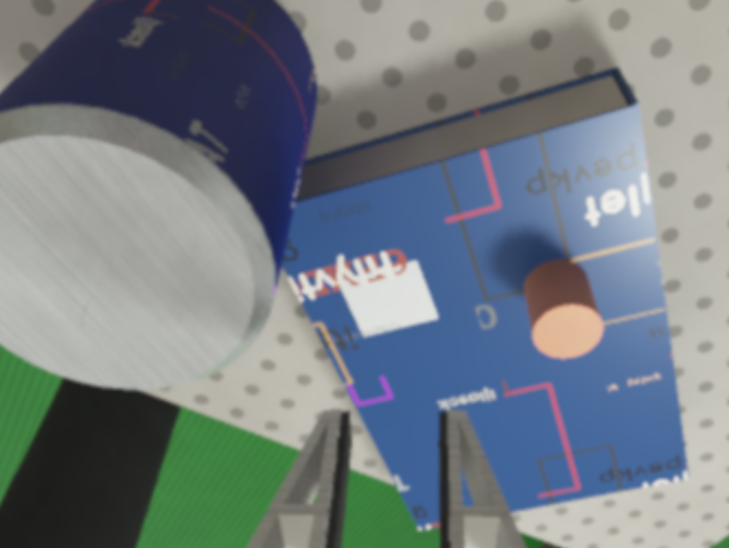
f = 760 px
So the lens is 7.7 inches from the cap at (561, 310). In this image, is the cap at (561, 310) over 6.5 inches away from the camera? Yep
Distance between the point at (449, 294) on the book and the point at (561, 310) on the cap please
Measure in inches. 1.4
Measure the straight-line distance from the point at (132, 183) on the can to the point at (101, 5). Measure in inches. 2.4
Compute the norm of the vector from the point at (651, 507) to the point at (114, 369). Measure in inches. 9.8
